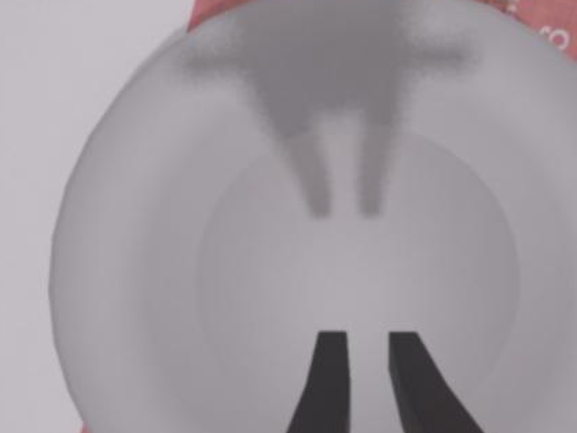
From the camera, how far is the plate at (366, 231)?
20.9 cm
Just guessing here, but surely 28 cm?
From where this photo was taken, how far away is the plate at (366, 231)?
20.9 cm
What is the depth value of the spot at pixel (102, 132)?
18.9 cm
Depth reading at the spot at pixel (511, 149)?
19.2 cm
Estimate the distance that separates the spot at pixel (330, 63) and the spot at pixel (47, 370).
18.8 cm
